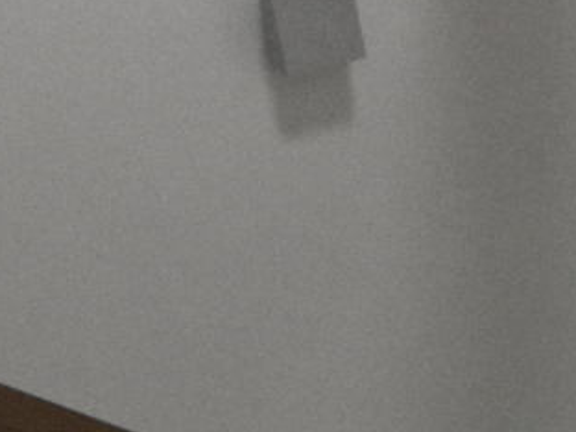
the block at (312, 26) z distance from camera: 0.358 m
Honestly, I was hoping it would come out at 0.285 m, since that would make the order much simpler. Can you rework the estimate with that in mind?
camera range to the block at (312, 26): 0.358 m
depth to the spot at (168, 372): 0.402 m
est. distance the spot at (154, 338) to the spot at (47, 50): 0.108 m
